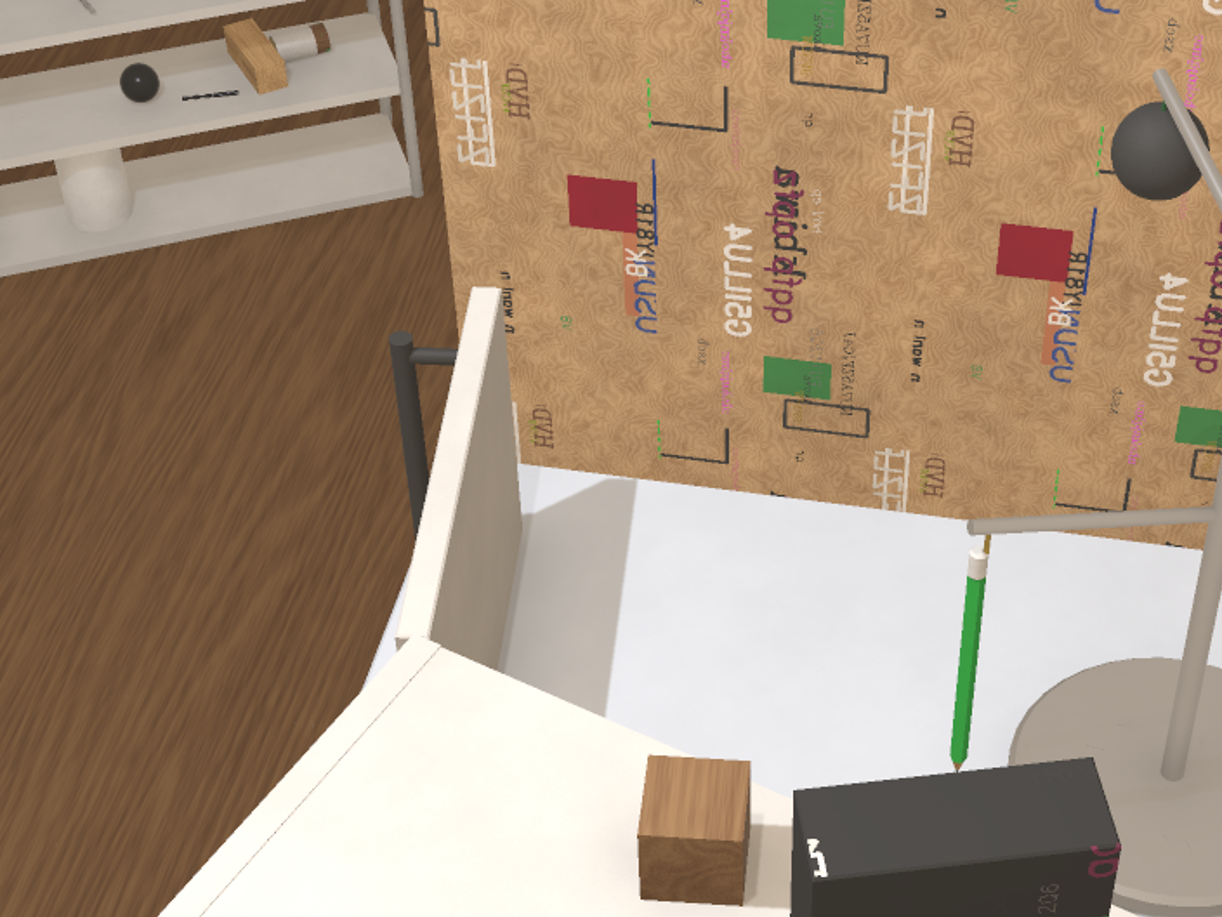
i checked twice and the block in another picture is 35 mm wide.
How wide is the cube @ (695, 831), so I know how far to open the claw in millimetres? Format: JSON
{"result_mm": 39}

